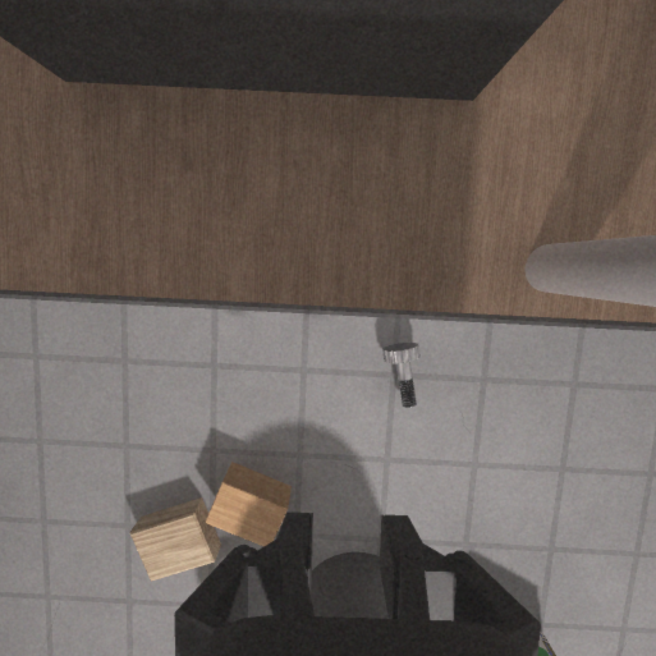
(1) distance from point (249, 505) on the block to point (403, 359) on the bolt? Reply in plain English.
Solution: I'd say 4.3 inches.
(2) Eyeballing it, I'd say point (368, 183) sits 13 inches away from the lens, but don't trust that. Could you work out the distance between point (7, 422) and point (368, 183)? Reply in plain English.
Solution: Roughly 27.7 inches.
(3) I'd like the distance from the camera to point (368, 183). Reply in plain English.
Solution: 32.2 inches, roughly.
